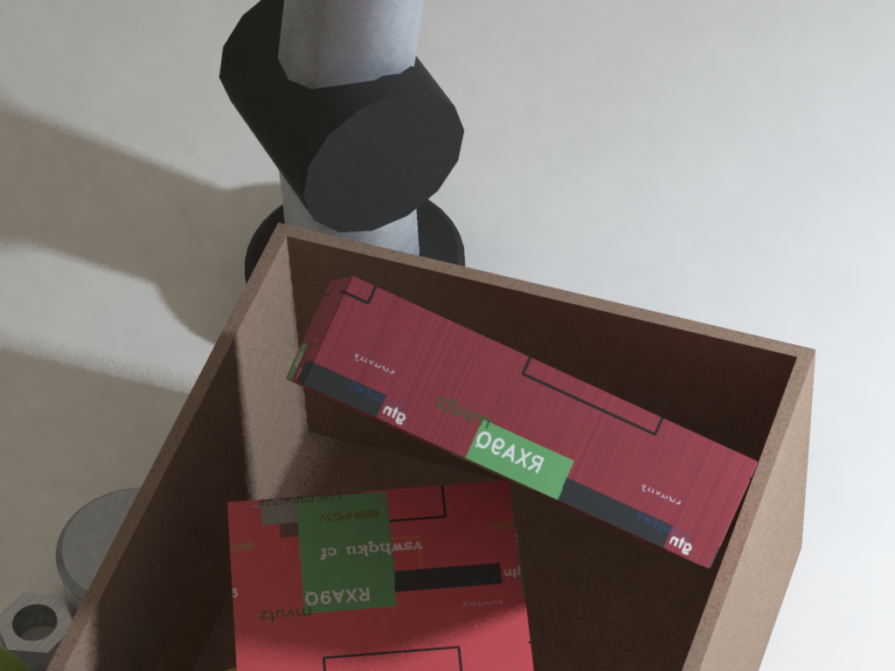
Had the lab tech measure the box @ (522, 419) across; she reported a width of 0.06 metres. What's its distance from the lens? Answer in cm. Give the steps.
True span ≈ 6.0 cm (from the question)
Opposite edges: (497, 475), (547, 365)
Apparent span = √((547 − 497)² + (475 − 365)²) = 121 px
Focal length ≈ 3270 px
Depth = focal length × true span ÷ apparent span = 3270 × 6.0 ÷ 121 = 162.1 cm
